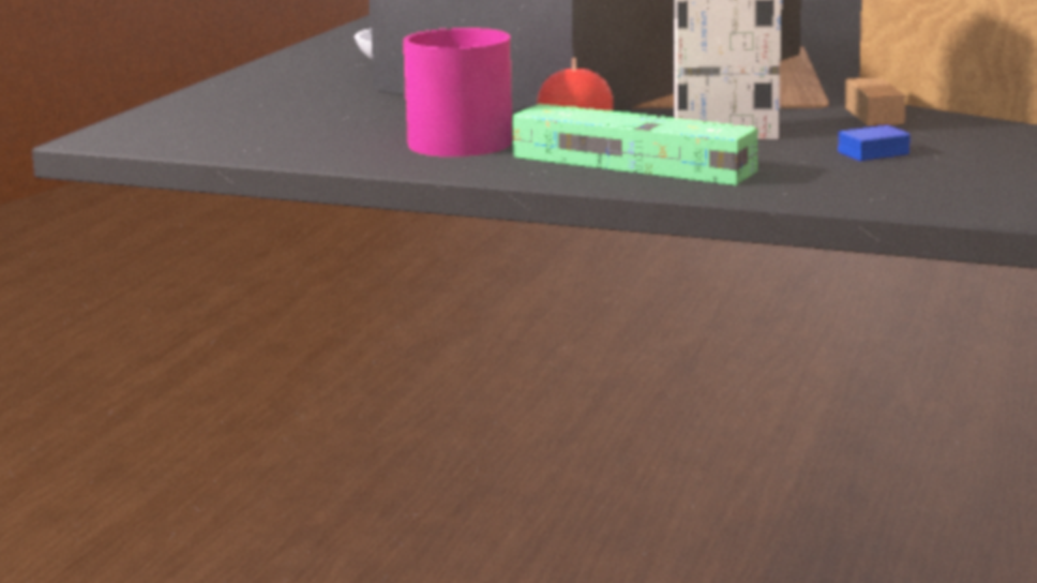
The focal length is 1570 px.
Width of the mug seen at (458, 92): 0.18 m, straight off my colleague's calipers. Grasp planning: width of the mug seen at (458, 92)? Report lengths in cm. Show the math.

Physical size = 18.0 cm, as given
There's nothing to calculate: the width is 18.0 cm.
